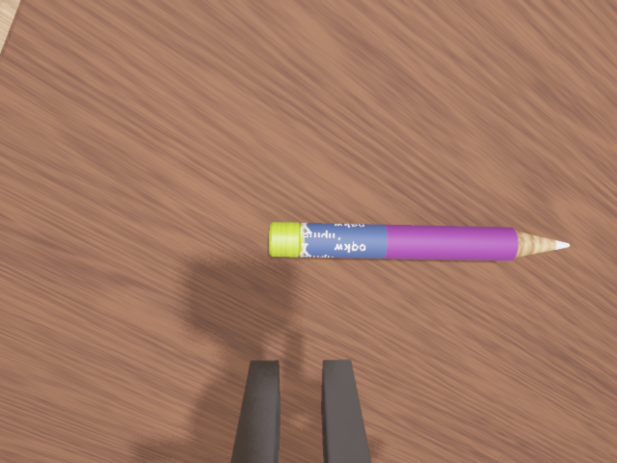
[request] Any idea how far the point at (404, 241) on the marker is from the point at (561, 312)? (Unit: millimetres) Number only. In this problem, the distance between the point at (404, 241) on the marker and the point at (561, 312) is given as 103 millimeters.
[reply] 103
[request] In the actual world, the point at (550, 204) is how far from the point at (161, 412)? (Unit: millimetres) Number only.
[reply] 233
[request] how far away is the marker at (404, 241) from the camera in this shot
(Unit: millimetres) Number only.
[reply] 205
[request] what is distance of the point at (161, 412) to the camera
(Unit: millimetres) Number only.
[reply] 276
